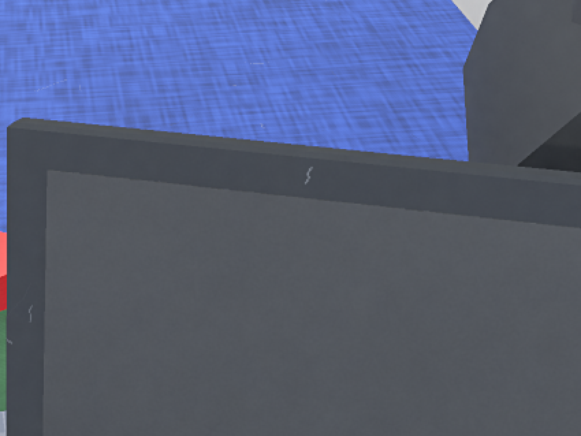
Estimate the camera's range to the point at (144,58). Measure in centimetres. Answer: 77.9 cm.
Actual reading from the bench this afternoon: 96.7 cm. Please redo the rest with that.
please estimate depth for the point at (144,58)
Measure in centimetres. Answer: 96.7 cm.
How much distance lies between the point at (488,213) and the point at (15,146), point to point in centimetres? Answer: 11.9 cm.
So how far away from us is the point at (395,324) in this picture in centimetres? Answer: 28.1 cm.
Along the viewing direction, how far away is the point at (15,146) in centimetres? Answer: 28.3 cm.
